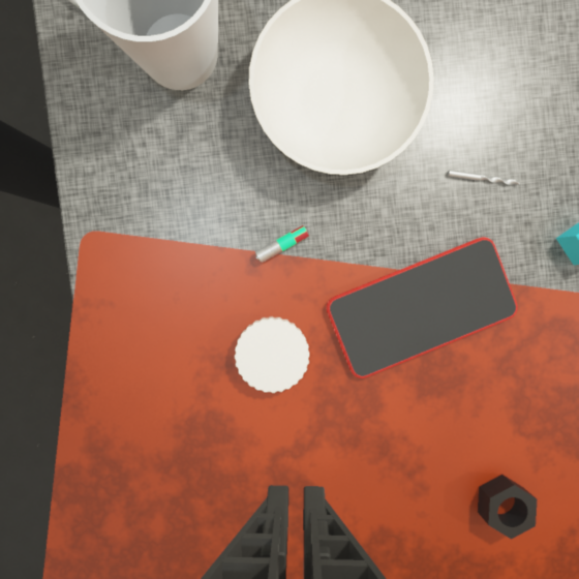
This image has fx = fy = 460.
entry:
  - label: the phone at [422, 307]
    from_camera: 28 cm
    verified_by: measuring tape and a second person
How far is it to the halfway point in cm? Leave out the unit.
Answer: 14
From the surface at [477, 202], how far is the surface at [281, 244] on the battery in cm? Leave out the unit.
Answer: 12.4
